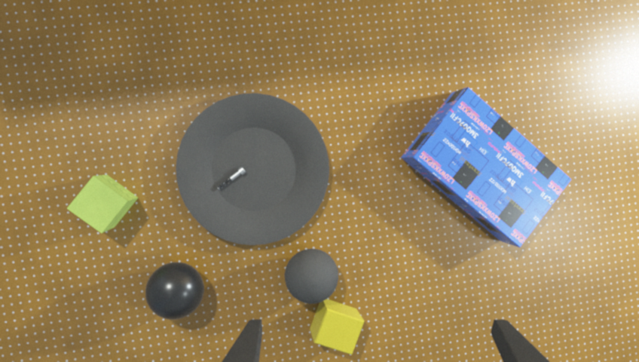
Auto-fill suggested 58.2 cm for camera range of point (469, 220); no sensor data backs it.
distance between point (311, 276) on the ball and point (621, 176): 40.3 cm.
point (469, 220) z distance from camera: 52.5 cm.
